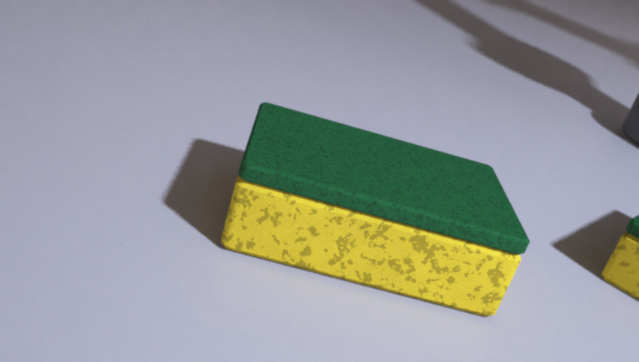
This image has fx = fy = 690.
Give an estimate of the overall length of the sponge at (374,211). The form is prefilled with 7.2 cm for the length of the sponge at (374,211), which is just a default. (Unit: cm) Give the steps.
Distance from the camera: about 21.9 cm
Opposite edges: (238, 173), (525, 250)
Span in the image = sqrt((525 - 238)^2 + (250 - 173)^2) = 297 px
Actual span = distance from the camera * span in the image / focal length = 21.9 * 297 / 690 = 9.4 cm
